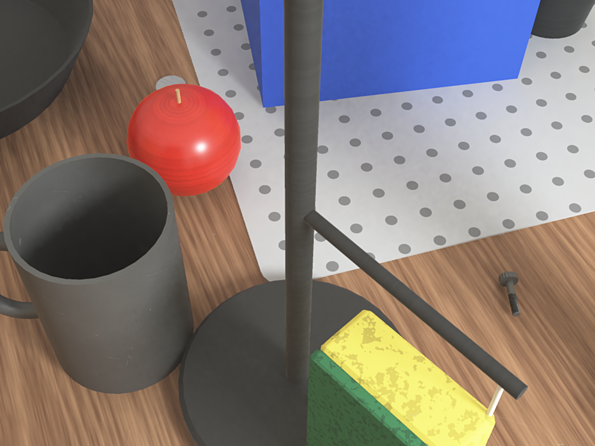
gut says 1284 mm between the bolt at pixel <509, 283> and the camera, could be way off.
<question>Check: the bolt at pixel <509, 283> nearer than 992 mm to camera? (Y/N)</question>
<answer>Y</answer>
